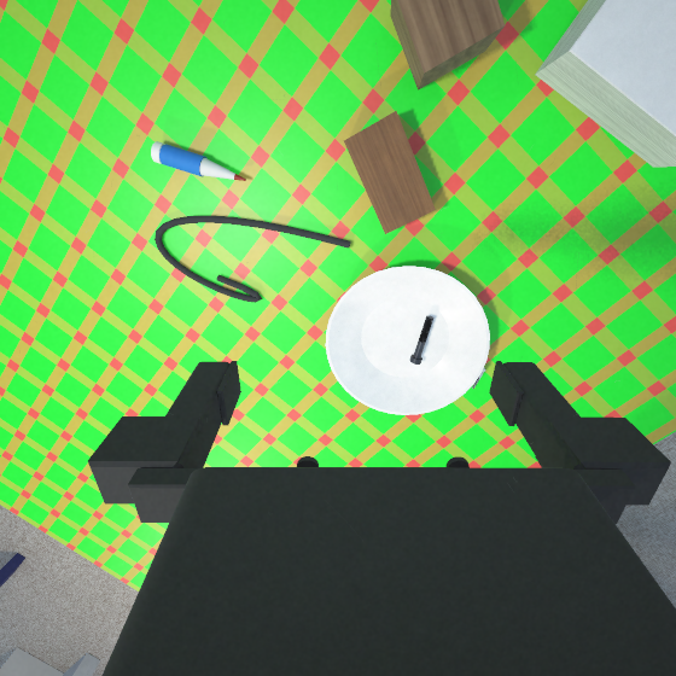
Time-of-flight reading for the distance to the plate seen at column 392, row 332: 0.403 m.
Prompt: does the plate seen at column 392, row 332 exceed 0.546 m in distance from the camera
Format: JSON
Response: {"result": false}

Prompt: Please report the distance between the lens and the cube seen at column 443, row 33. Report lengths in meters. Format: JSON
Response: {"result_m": 0.261}

